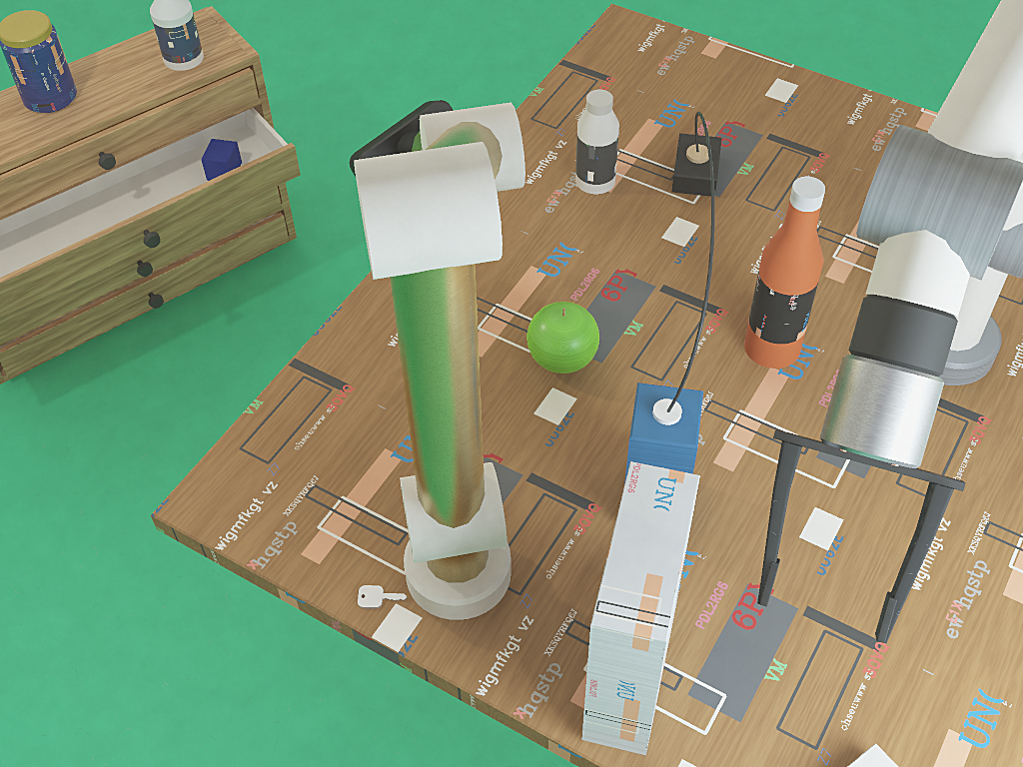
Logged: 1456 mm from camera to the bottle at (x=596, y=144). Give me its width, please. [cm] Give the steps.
Depth = 145.6 cm, as given
Opposite edges: (576, 140), (617, 143)
Size in pixels = sqrt((617 - 576)^2 + (143 - 140)^2) = 41 px
Focal length ≈ 1270 px
Real size = depth * size in pixels / focal length = 145.6 * 41 / 1270 = 4.7 cm
